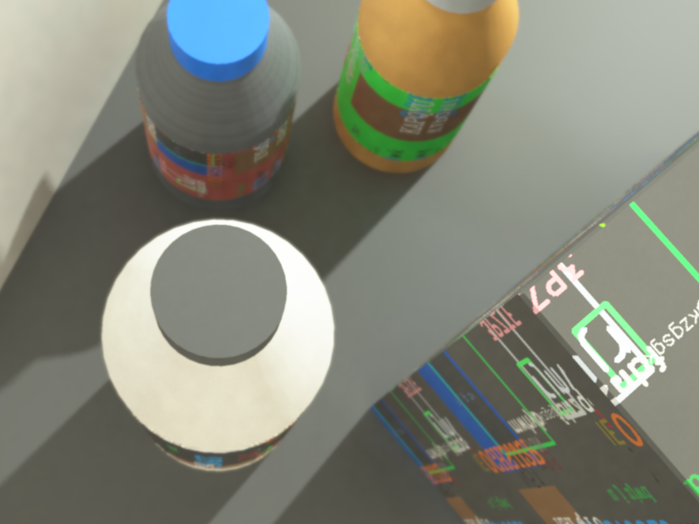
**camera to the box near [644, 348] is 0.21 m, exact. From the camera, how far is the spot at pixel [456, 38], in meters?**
0.334 m.

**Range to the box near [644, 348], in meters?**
No need to estimate: it's 0.21 m.

